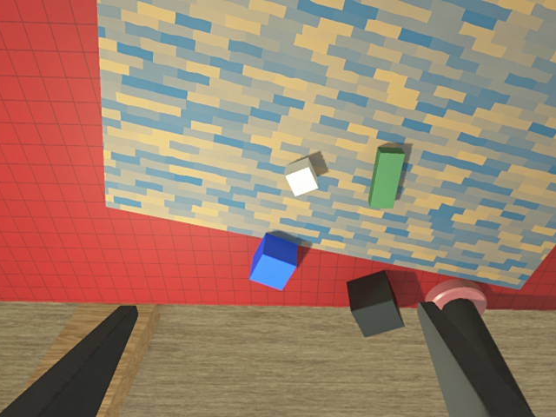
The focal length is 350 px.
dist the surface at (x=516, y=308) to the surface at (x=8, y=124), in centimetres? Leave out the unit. 75.5
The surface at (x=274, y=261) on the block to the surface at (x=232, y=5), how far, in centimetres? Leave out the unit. 29.1
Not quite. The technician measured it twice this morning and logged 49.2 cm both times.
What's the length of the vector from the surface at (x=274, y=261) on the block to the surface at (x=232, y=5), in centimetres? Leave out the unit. 49.2
